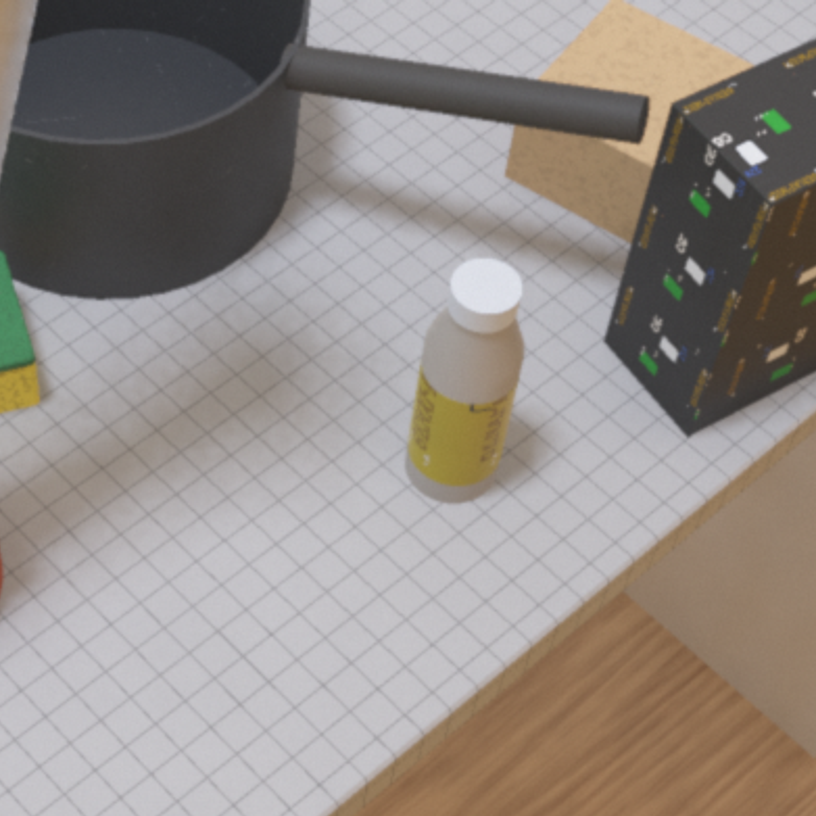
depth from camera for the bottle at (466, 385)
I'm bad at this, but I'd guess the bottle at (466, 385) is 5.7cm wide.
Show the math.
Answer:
True size ≈ 4.2 cm
Edges: (420, 371), (514, 390)
Size in pixels = √((514 − 420)² + (390 − 371)²) = 96 px
Focal length ≈ 1970 px
Depth = focal length × true size / size in pixels = 1970 × 4.2 / 96 = 86.2 cm
